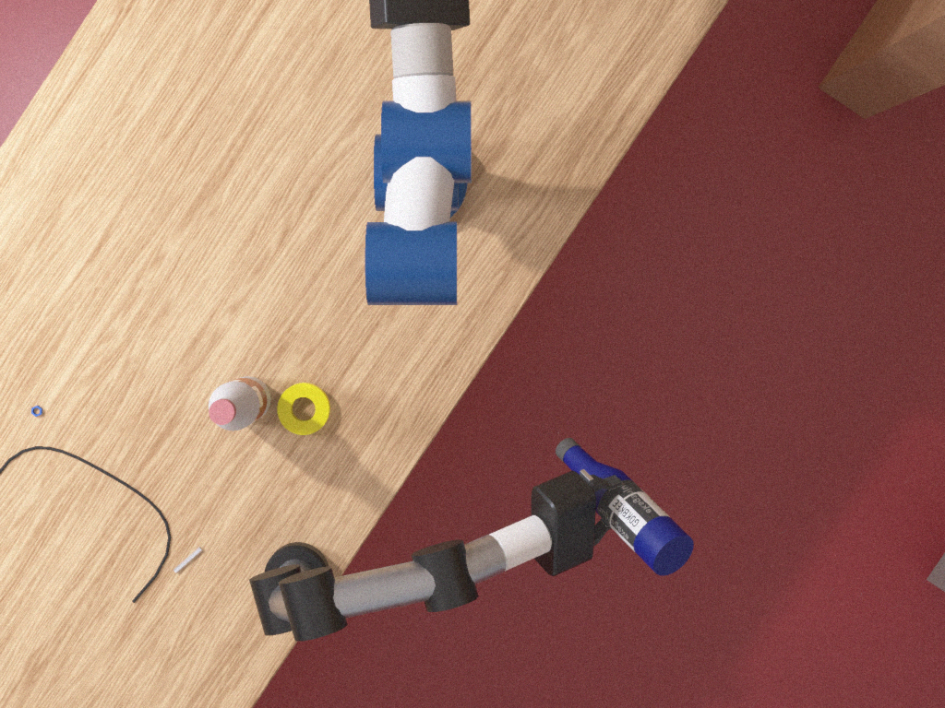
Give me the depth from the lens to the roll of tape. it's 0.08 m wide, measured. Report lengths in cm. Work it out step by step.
Real size = 8.0 cm (as stated)
Opposite edges: (280, 420), (327, 397)
Apparent size = sqrt((327 - 280)^2 + (420 - 397)^2) = 52 px
Focal length: about 1670 px
Depth = focal length * real size / apparent size = 1670 * 8.0 / 52 = 256.9 cm
